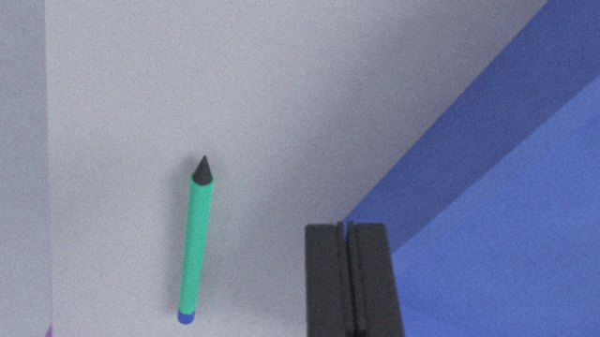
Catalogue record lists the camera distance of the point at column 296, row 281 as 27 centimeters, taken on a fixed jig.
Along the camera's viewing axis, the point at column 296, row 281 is 27 centimeters out.
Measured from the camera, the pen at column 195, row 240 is 23.7 centimeters away.
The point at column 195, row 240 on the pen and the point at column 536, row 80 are 16.4 centimeters apart.
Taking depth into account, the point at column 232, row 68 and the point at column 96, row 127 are 7 centimeters apart.
